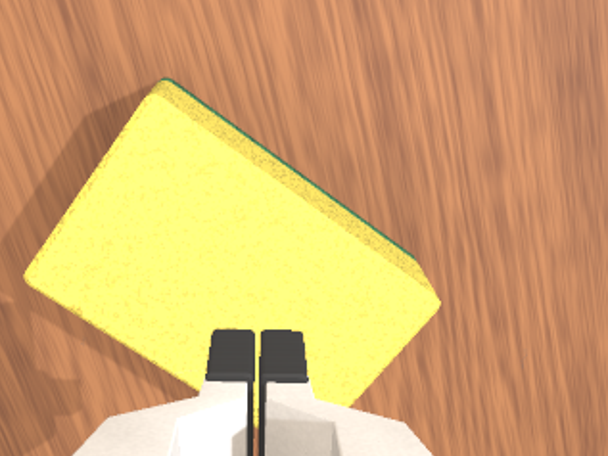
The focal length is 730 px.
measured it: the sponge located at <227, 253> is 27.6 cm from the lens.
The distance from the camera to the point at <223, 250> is 27.5 cm.
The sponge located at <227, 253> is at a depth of 27.6 cm.
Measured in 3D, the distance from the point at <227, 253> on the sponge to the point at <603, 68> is 17.4 cm.
